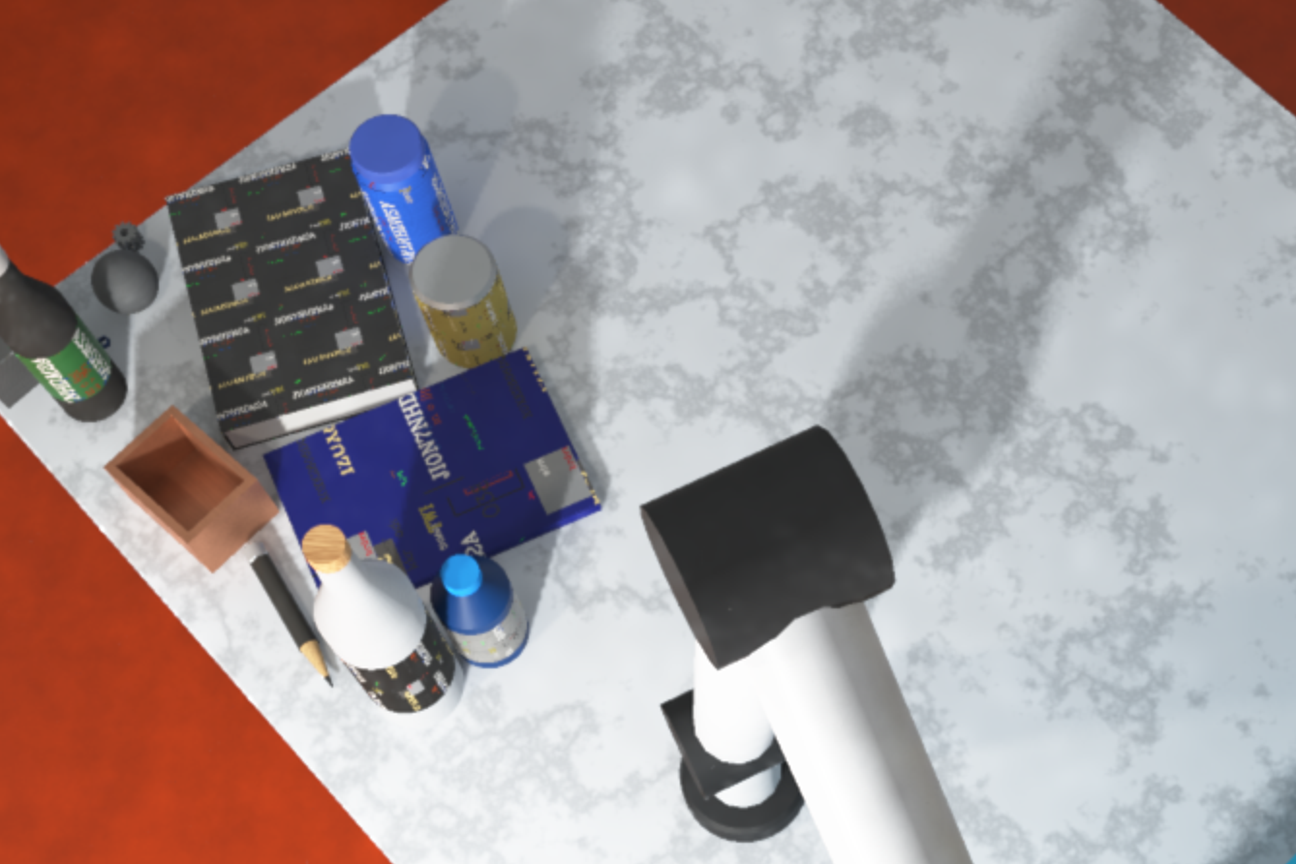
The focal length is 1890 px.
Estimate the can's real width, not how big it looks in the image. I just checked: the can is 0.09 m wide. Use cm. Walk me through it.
Real size ~ 9.0 cm (as stated)
So the width is 9.0 cm.
